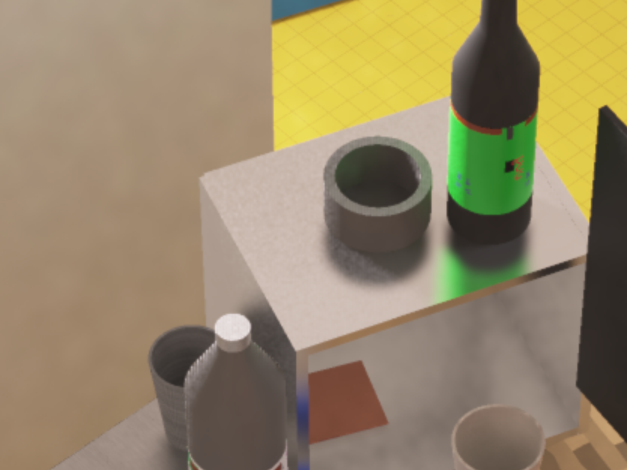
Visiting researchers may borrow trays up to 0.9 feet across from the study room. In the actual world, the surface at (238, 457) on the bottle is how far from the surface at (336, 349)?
The surface at (238, 457) on the bottle and the surface at (336, 349) are 1.1 feet apart.
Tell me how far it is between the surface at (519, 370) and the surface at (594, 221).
Going straight from the surface at (519, 370) to the surface at (594, 221) covers 1.1 feet.
